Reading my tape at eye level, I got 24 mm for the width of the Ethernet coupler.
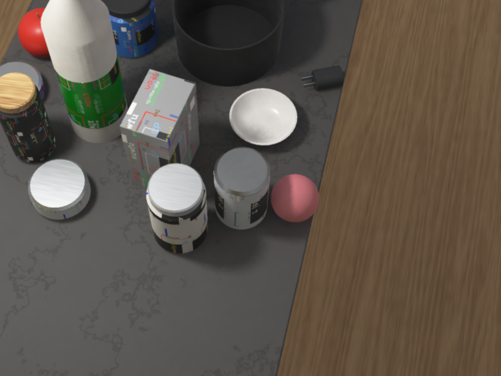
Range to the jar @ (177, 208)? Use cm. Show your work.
Real size: about 7.3 cm
Opposite edges: (149, 210), (206, 206)
Size in the image = sqrt((206 - 149)^2 + (210 - 206)^2) = 57 px
Focal length: about 810 px
Depth = focal length * real size / size in the image = 810 * 7.3 / 57 = 103.7 cm
